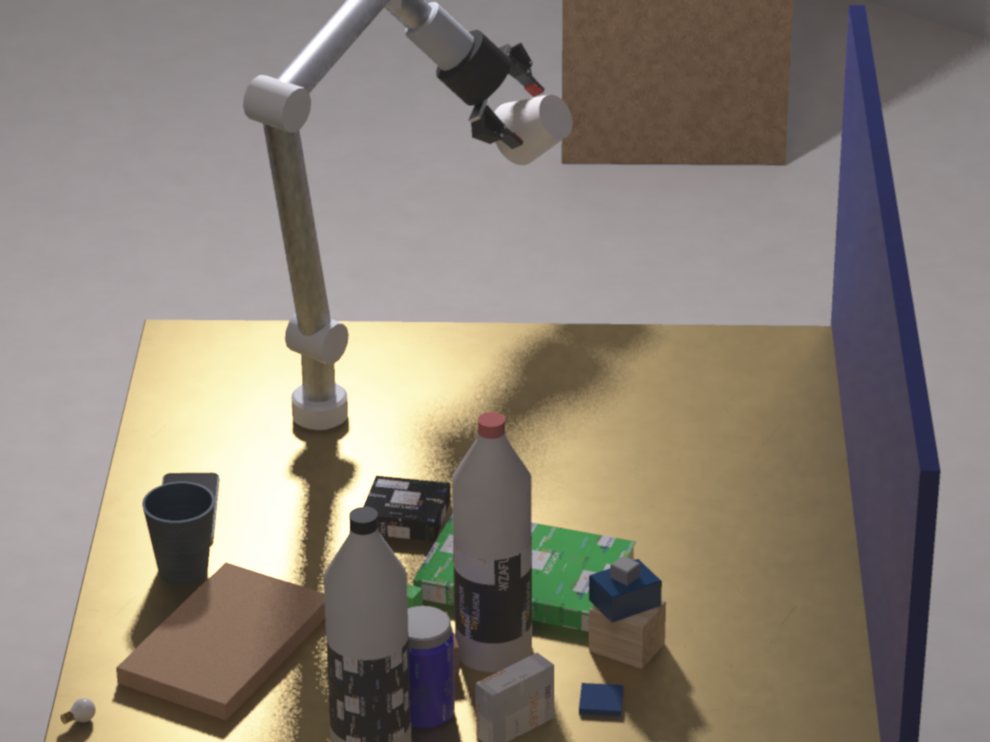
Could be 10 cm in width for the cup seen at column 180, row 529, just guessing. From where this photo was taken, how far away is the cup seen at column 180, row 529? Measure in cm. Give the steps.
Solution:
Actual size ~ 7.2 cm
Edges: (149, 533), (211, 533)
Apparent size = 211 - 149 = 62 px
Focal length ~ 3160 px
Depth = focal length * actual size / apparent size = 3160 * 7.2 / 62 = 367.0 cm
